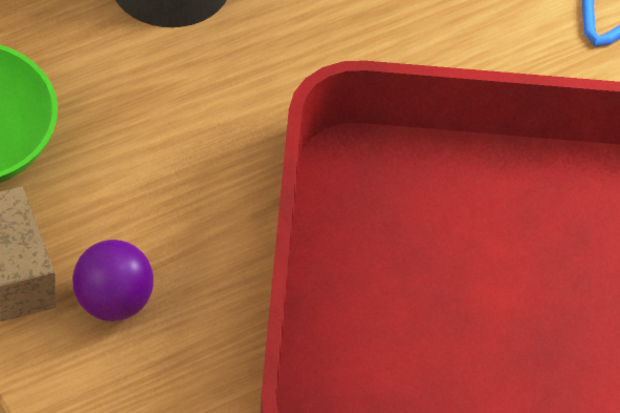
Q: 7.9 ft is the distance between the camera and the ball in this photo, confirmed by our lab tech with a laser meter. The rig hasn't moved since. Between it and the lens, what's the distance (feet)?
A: 7.9
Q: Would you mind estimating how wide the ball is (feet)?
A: 0.2
